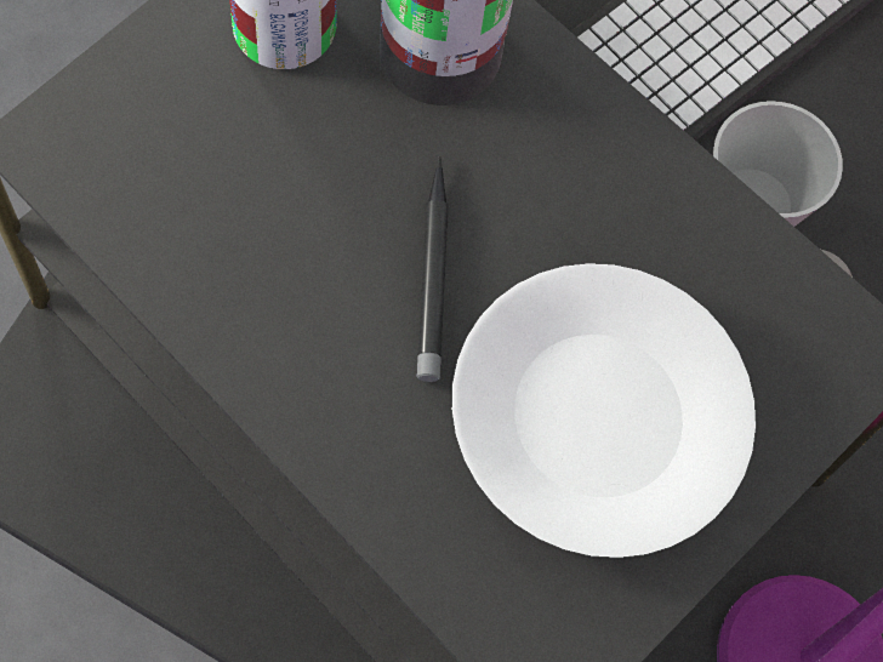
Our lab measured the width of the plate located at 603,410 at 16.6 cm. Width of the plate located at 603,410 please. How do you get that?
Actual size = 16.6 cm (as stated)
No estimate is needed, so the answer is 16.6 cm.
